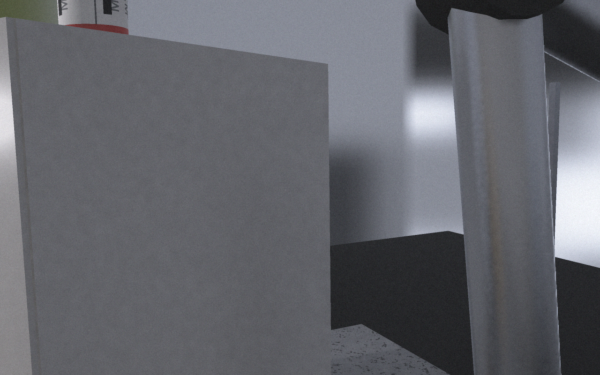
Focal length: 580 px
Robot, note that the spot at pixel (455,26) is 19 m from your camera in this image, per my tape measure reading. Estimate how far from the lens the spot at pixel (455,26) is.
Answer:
About 19 inches, going by the photo. Is 19 m a typo?
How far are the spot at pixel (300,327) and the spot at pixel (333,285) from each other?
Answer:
about 151.4 inches
